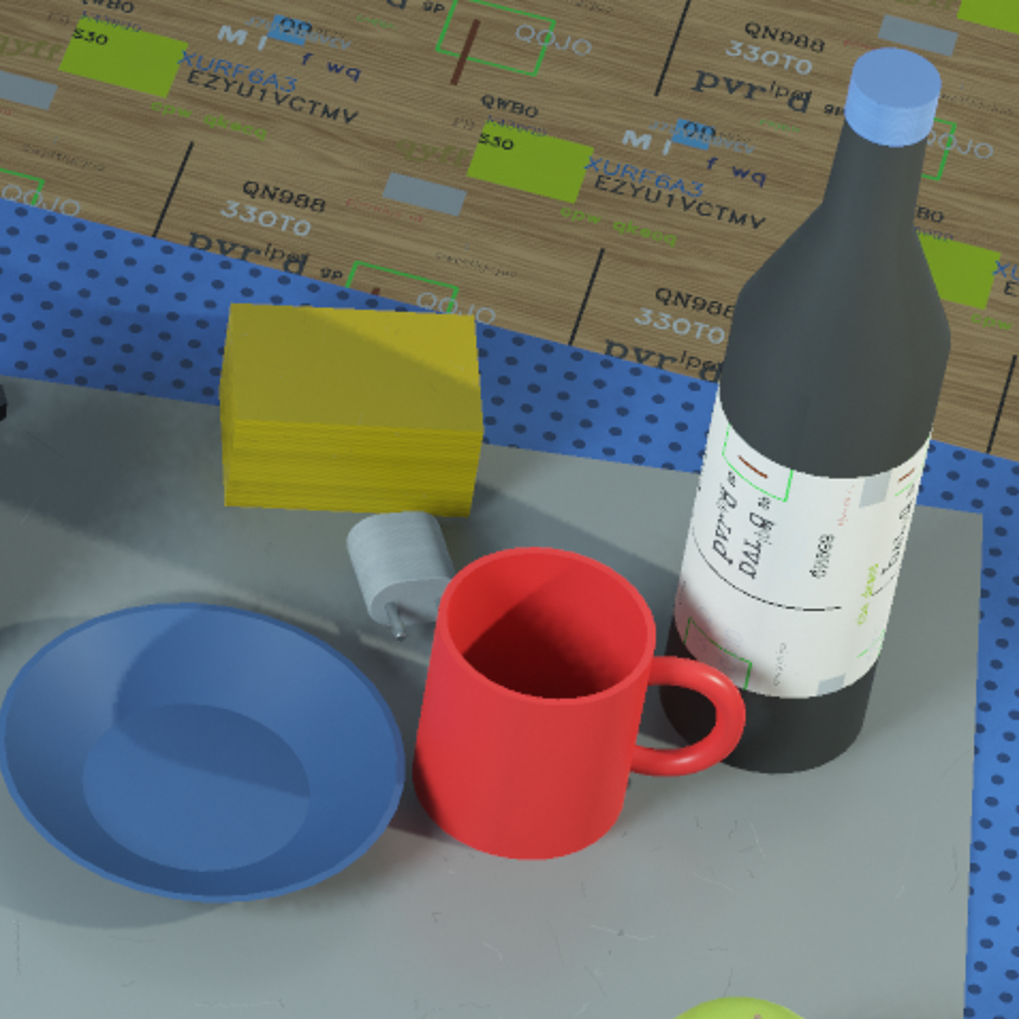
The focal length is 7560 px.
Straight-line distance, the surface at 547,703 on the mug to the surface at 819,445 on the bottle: 0.13 m.
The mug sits 2.62 m from the camera.
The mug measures 0.11 m across.
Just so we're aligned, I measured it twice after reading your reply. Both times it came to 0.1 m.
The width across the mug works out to 0.1 m.
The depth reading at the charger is 2.56 m.
